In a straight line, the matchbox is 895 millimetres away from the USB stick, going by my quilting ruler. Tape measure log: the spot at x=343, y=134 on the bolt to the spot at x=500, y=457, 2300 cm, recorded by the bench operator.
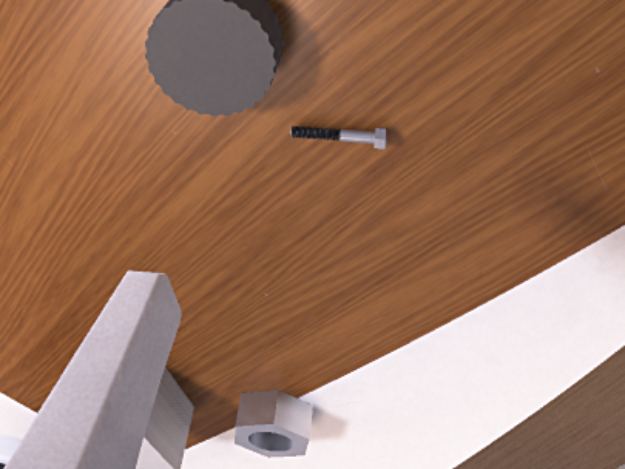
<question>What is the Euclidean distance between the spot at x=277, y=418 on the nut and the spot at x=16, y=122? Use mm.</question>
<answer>Roughly 184 millimetres</answer>
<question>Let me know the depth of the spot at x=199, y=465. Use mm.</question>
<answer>Roughly 402 millimetres</answer>
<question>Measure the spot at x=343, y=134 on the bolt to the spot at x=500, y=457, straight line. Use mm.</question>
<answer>I think there's been a mix-up: it looks like 2343 millimetres, not 2300 cm.</answer>
